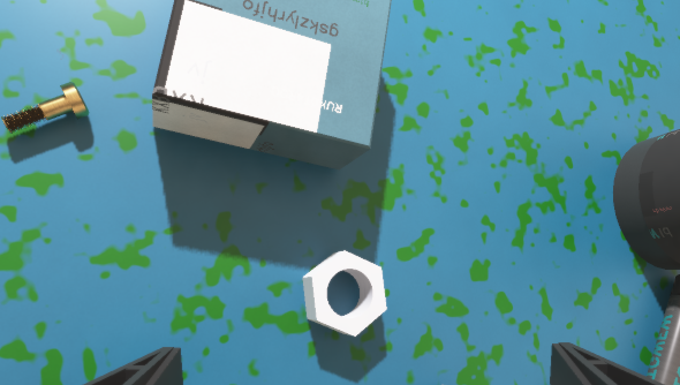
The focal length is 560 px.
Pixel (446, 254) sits 222 mm from the camera.
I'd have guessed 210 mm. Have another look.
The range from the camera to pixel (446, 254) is 222 mm.
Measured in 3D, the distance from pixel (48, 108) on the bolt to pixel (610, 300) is 232 mm.
